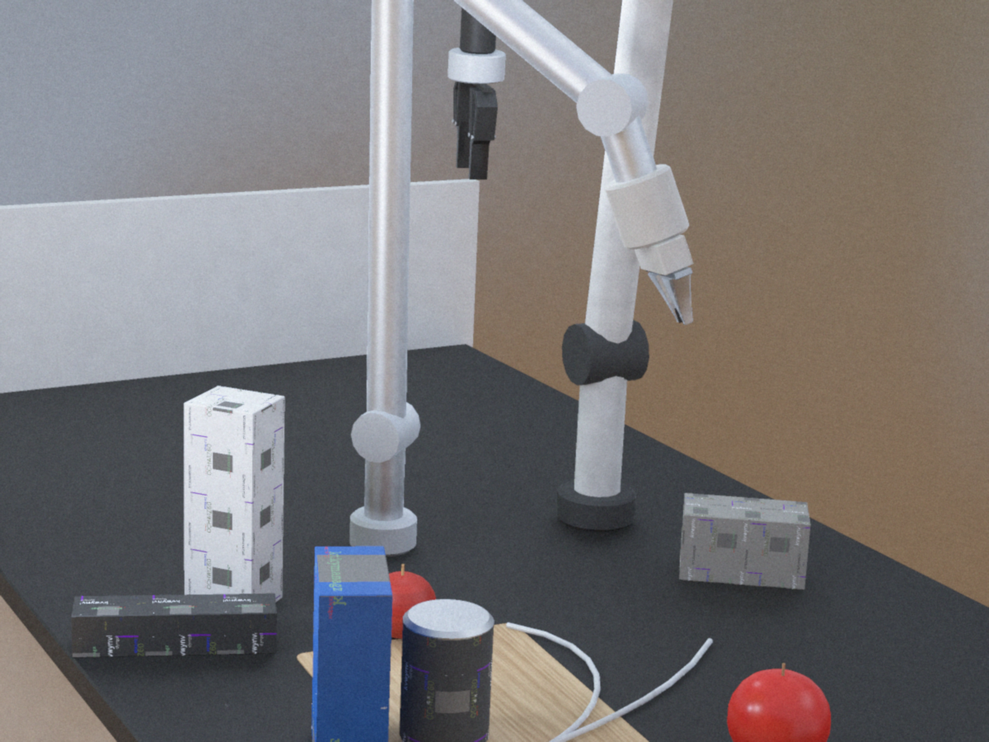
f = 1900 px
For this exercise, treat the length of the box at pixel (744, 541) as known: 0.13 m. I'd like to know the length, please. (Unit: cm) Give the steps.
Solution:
Physical size = 13.0 cm (your figure)
No estimate is needed, so the answer is 13.0 cm.
